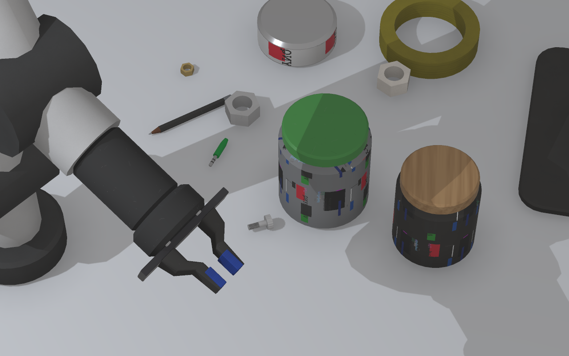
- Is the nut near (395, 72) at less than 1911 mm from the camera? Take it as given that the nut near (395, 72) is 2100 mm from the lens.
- No
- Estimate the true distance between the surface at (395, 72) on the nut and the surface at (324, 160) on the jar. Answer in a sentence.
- It comes to 302 mm.
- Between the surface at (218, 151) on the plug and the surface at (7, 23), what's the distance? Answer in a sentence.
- I get 573 mm.
